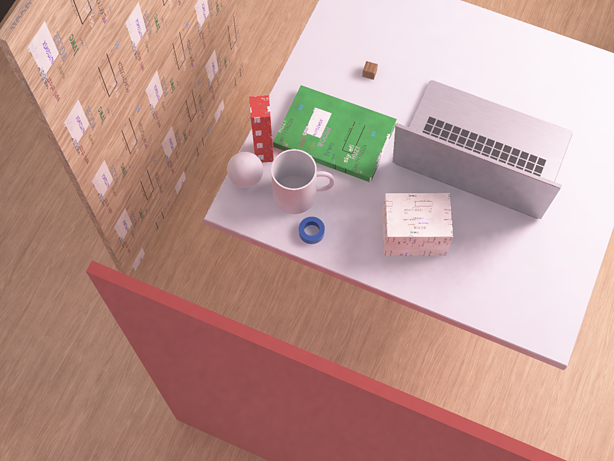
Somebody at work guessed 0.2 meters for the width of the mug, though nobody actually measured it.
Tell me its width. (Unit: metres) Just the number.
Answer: 0.12
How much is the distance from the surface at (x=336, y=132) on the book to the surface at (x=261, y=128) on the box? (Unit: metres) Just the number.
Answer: 0.2
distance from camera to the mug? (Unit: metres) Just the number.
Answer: 1.96
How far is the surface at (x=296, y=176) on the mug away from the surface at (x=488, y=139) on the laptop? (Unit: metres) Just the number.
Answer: 0.42
